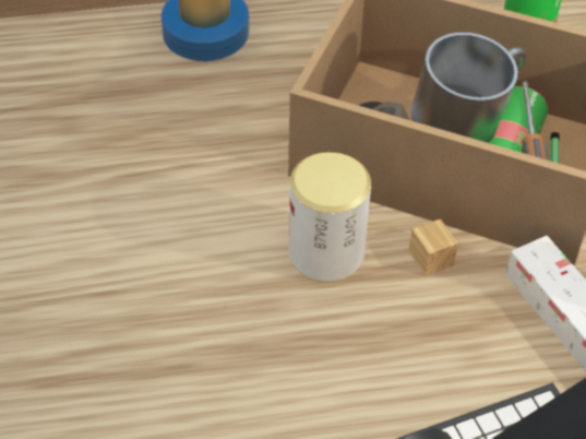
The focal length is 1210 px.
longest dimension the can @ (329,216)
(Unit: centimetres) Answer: The span of the can @ (329,216) along its longest direction is 12.5 cm.
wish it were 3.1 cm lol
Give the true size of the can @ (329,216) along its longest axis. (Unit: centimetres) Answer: Along its longest axis, the can @ (329,216) measures 12.5 cm.
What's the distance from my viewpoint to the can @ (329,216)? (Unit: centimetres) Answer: The can @ (329,216) has a depth from the camera of 108.7 cm.
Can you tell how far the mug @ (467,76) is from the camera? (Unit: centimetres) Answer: In camera coordinates, the mug @ (467,76) has a depth of 123.8 cm.
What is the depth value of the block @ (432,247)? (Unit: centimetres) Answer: Relative to the camera, the block @ (432,247) sits at a depth of 114.4 cm.
